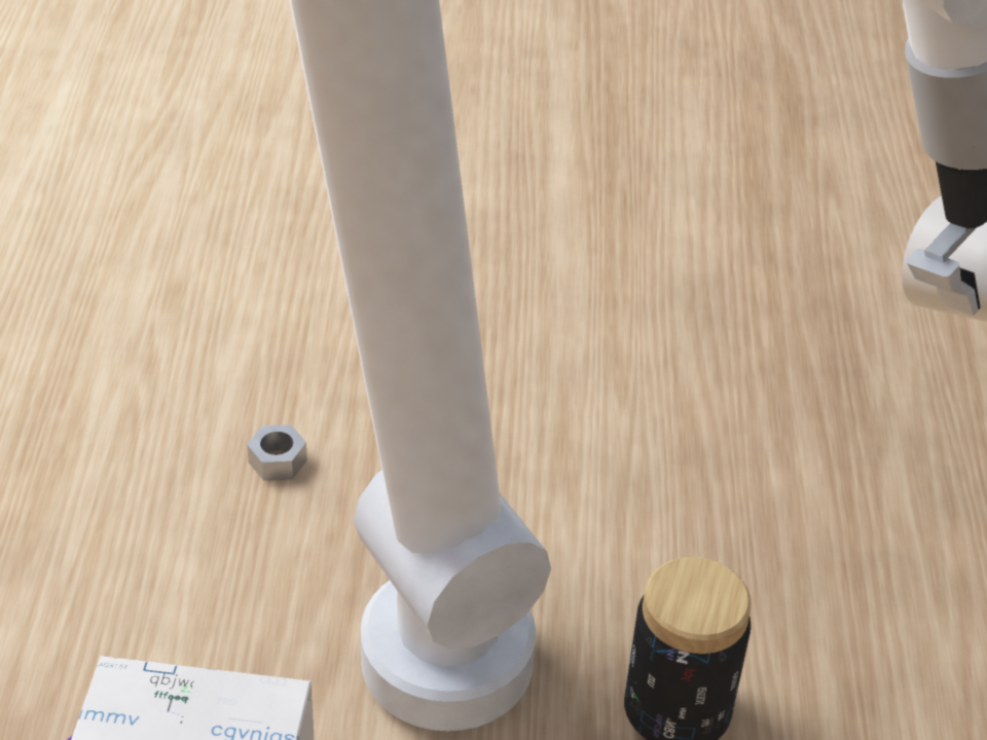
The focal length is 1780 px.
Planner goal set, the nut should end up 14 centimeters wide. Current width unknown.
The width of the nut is 3.6 centimeters.
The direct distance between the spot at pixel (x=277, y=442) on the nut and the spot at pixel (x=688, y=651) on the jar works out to 33.4 centimeters.
